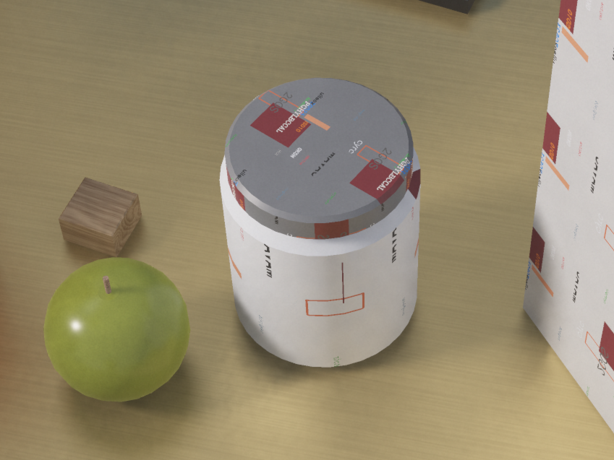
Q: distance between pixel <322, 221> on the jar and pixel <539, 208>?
I'd say 0.101 meters.
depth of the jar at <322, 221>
Maybe 0.674 meters.
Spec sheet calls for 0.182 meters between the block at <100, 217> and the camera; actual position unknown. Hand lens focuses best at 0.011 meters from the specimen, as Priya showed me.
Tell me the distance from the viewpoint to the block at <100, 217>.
Looks like 0.796 meters.
